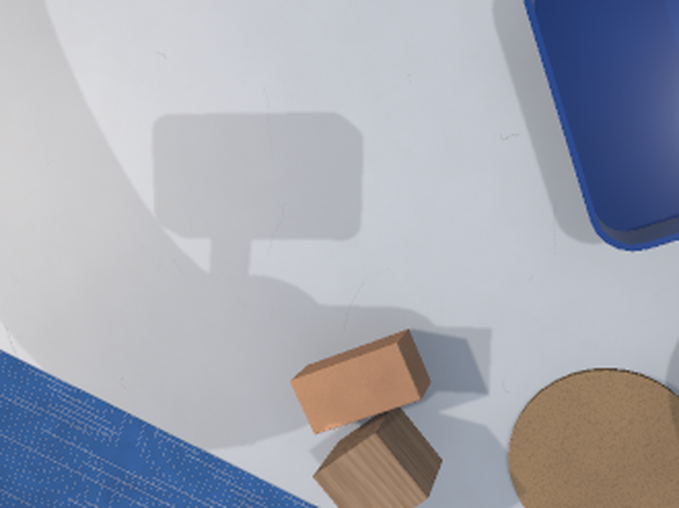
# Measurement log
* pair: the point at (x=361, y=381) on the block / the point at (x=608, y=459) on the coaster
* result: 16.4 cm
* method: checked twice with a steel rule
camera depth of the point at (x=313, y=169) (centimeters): 44.3
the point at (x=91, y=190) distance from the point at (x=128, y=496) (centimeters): 179.4
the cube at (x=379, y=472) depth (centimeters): 40.7
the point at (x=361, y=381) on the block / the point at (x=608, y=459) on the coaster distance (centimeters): 16.4
